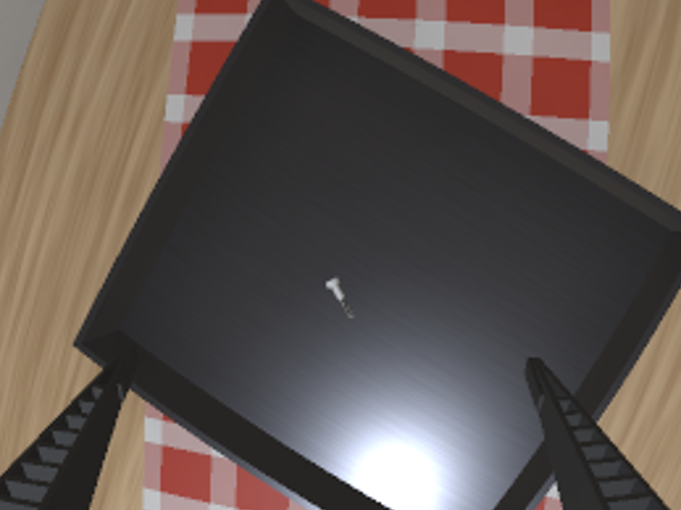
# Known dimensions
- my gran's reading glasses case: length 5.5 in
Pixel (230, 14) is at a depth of 14.7 in.
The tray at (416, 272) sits 14.3 in from the camera.
